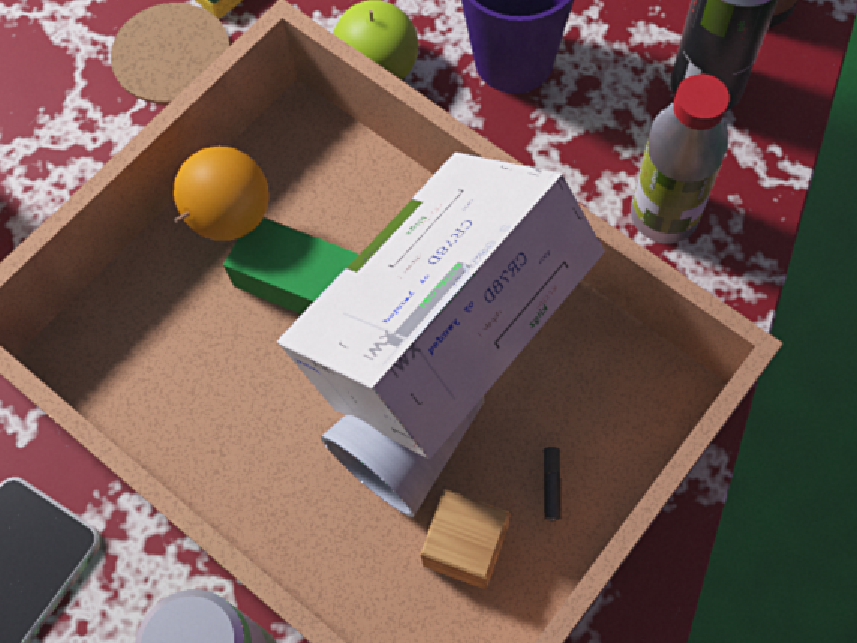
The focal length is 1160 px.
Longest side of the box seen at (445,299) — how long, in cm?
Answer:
The longest visible dimension of the box seen at (445,299) is 18.7 centimeters.
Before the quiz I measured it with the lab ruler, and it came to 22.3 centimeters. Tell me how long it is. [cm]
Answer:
The span of the box seen at (445,299) along its longest direction is 22.3 centimeters.
